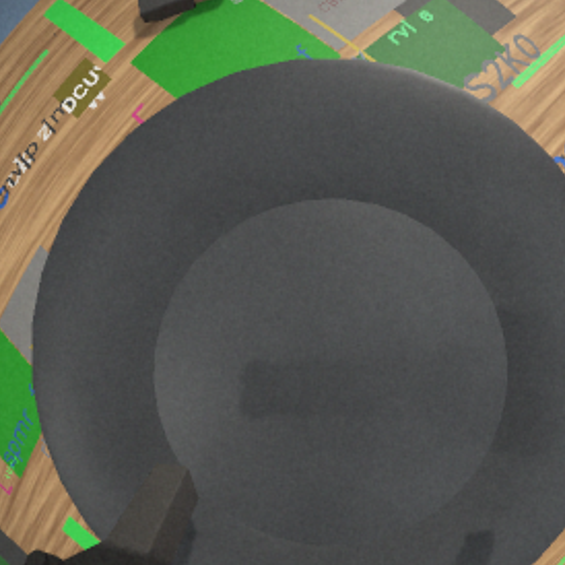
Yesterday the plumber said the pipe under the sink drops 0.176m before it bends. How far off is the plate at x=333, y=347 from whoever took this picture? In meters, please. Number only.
0.121
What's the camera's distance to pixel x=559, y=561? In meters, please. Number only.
0.114
